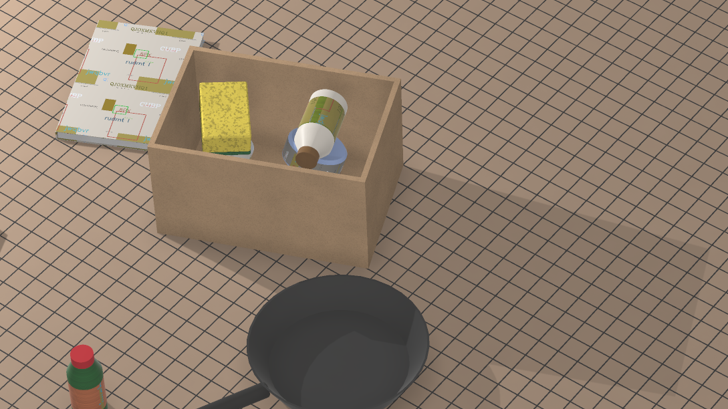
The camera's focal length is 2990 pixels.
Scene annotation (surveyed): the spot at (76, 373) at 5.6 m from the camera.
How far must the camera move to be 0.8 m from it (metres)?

It works out to 4.8 m.

